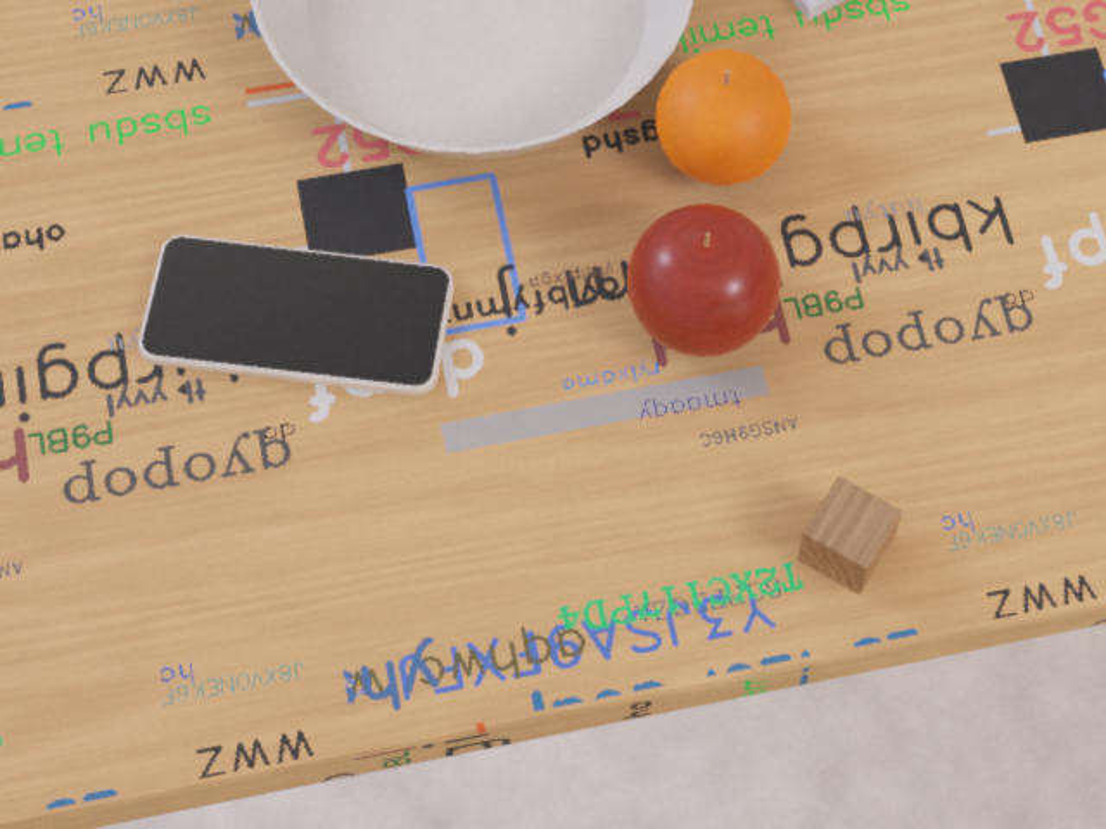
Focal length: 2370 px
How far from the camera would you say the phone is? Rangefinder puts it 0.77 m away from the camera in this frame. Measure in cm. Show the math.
Distance = 77.0 cm (as stated)
So the depth is 77.0 cm.
